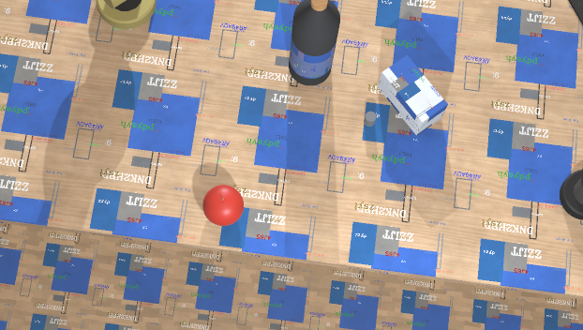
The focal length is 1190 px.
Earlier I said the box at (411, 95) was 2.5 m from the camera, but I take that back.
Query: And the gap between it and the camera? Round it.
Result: The camera is separated from the box at (411, 95) by 2.3 m.
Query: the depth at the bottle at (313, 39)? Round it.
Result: Relative to the camera, the bottle at (313, 39) sits at a depth of 2.2 m.
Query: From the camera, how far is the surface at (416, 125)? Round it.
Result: Seen from the camera, the surface at (416, 125) lies at a depth of 2.4 m.
